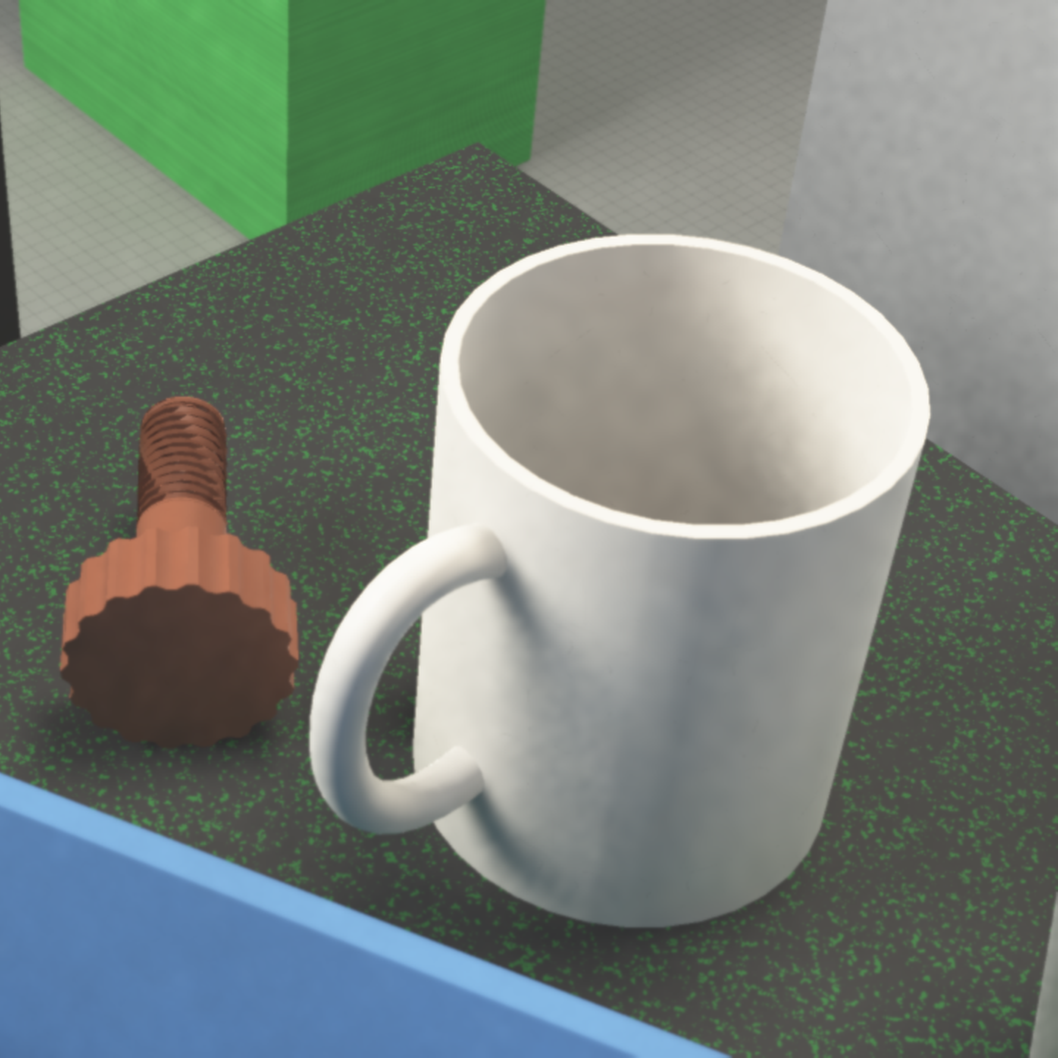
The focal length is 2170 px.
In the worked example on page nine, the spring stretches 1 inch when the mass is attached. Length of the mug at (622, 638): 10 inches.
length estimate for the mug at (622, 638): 10 inches.
